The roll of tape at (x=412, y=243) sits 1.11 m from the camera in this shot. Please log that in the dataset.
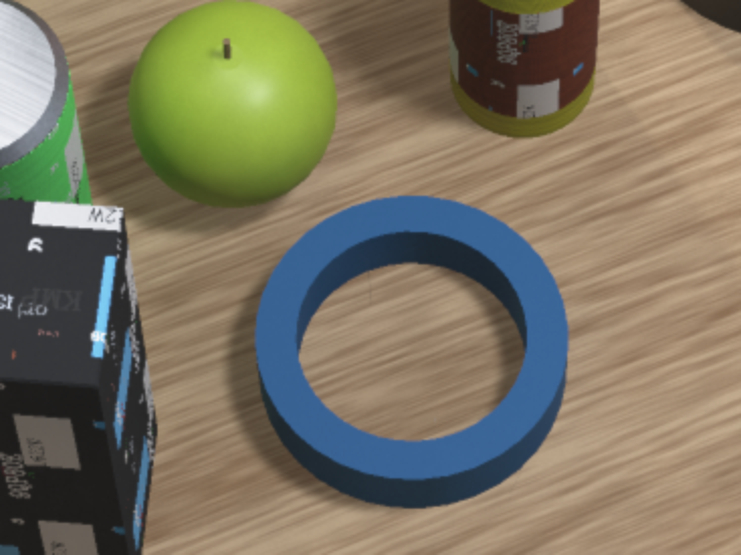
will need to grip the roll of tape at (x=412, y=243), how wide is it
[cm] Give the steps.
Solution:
Distance ≈ 111.0 cm (given)
Opposite edges: (257, 352), (566, 352)
Span in the image = 566 - 257 = 309 px
Focal length ≈ 3930 px
Actual span = distance · span in the image / focal length = 111.0 · 309 / 3930 = 8.7 cm
